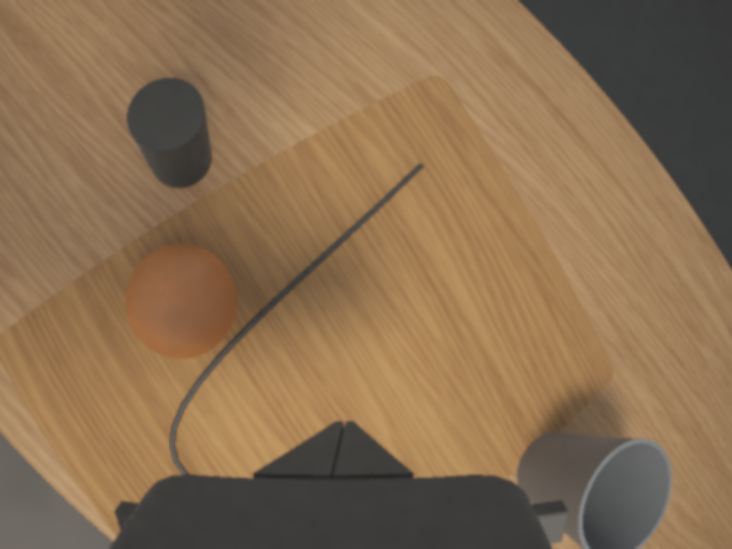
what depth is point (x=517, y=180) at 0.374 metres
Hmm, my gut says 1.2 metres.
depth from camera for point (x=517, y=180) 0.374 metres
